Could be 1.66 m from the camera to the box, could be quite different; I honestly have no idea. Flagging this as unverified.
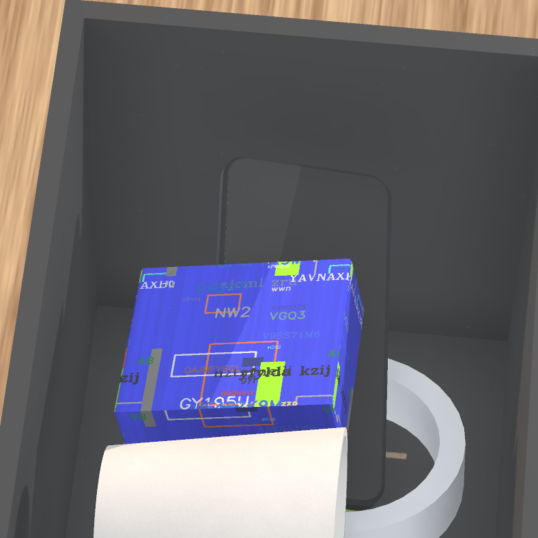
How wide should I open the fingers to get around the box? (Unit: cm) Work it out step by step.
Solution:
Depth ≈ 132.8 cm
Edge pixels: (125, 356), (359, 345)
Size in the image = √((359 − 125)² + (356 − 345)²) = 234 px
Focal length ≈ 3440 px
Actual size = depth × size in the image / focal length = 132.8 × 234 / 3440 = 9.0 cm
